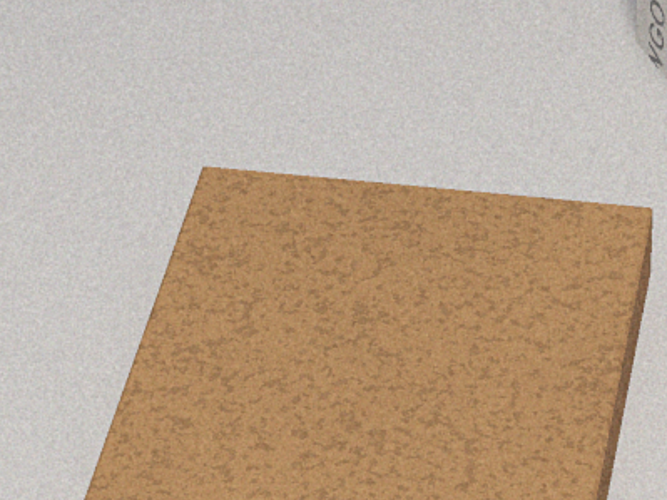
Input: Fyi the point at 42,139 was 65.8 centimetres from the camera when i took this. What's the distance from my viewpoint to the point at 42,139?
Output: 65.8 centimetres
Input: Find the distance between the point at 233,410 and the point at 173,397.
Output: roughly 1 centimetre
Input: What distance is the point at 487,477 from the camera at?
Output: roughly 56.2 centimetres
